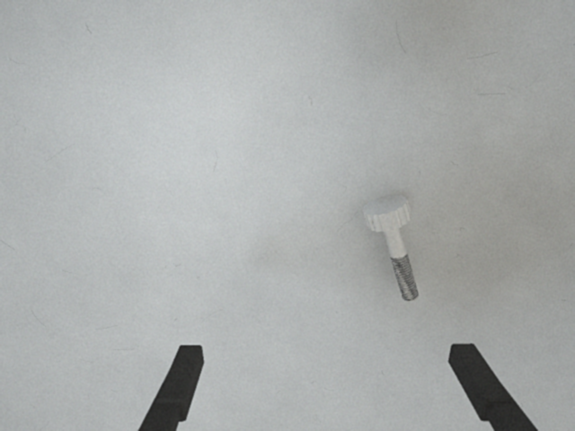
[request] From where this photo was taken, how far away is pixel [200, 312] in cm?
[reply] 17.9 centimeters
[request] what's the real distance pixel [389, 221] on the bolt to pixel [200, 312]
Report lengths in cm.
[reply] 10.4 centimeters
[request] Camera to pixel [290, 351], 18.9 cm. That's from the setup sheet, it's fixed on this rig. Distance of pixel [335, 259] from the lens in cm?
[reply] 17 centimeters
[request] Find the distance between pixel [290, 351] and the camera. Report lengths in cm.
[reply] 18.9 centimeters
